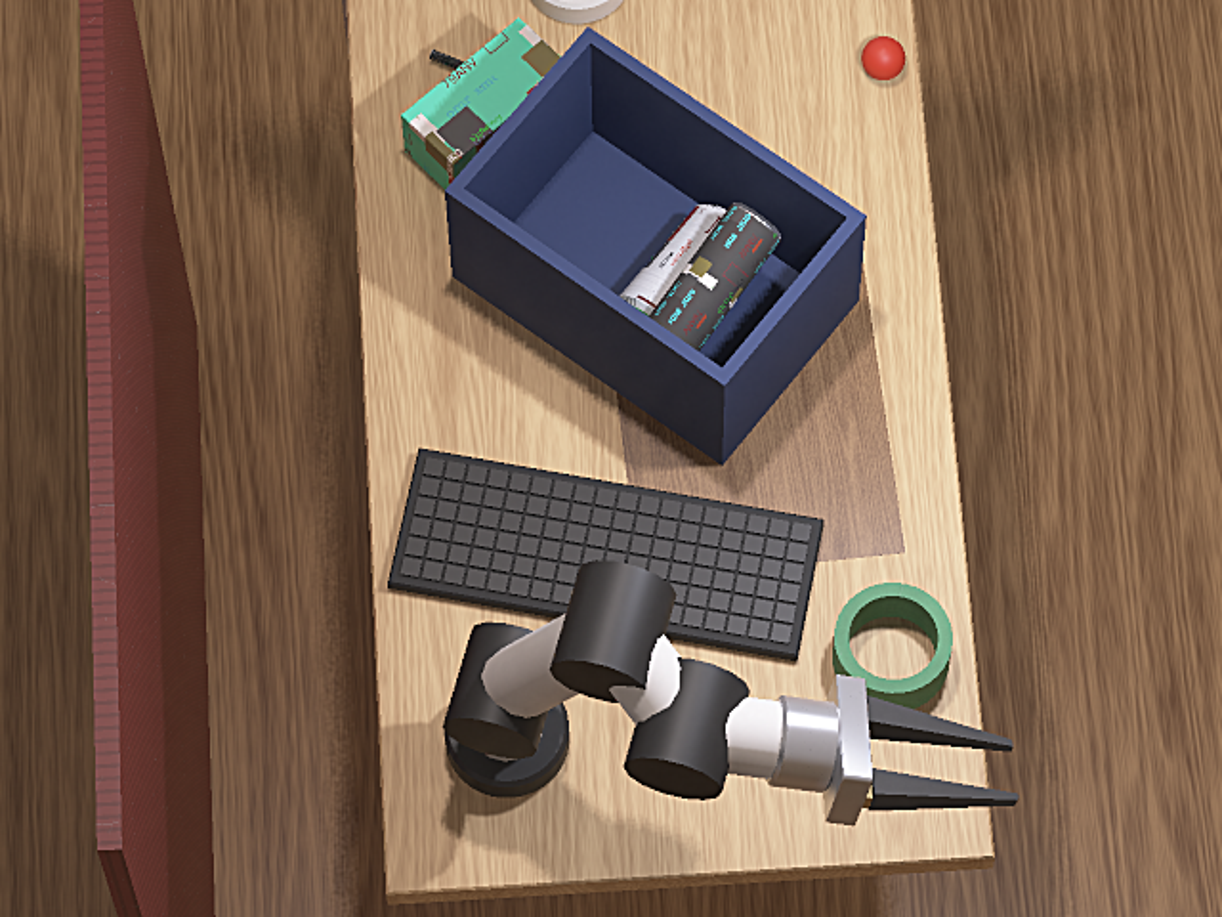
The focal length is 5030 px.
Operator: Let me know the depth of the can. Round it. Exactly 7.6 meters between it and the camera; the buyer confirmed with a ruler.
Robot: 7.6 meters
